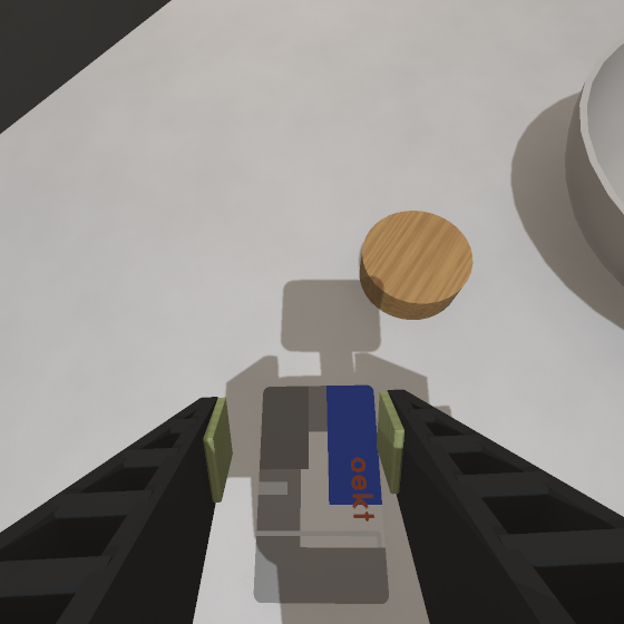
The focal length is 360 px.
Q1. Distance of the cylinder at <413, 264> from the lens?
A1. 176 millimetres

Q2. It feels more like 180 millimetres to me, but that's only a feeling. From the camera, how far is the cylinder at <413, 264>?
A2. 176 millimetres

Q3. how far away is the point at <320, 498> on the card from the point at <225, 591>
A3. 51 millimetres

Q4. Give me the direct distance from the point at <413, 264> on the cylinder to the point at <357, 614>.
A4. 150 millimetres

